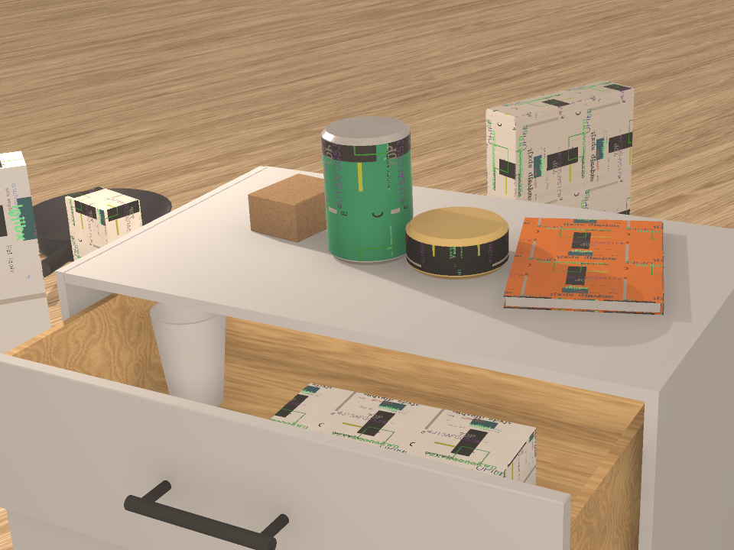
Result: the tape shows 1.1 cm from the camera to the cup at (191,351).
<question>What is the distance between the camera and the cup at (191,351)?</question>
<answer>1.1 cm can't be right. It looks like about 1.115 m.</answer>
